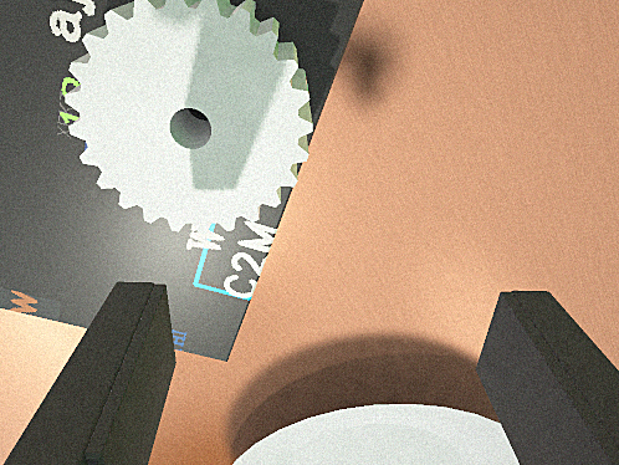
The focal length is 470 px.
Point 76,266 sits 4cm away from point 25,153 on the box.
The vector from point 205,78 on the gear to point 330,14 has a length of 3.7cm.
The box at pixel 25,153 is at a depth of 13.3cm.
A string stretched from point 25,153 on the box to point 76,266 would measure 4cm.
